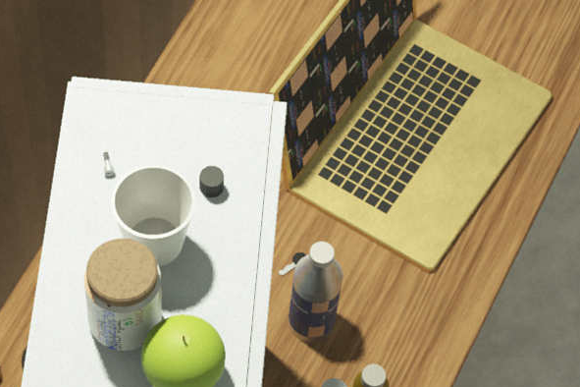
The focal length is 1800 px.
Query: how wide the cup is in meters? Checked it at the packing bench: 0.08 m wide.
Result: 0.08 m.
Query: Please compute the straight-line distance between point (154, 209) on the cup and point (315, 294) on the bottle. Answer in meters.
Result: 0.5 m.
